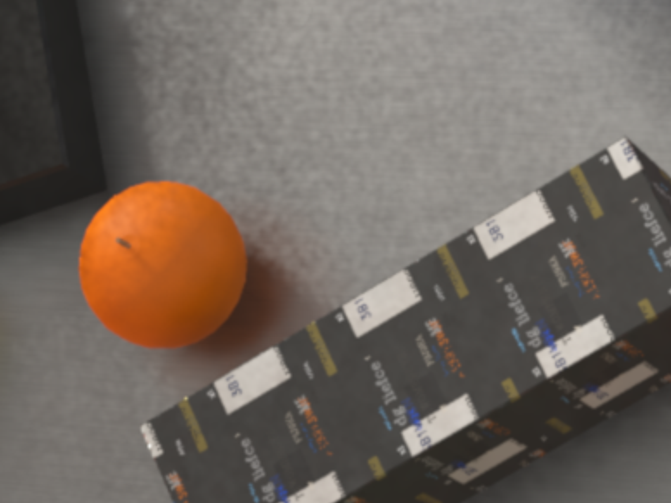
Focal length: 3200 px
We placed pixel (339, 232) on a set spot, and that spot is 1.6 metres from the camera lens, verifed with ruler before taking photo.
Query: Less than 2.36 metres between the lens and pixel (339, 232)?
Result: yes
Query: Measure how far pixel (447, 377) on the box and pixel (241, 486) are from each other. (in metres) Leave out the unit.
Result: 0.11
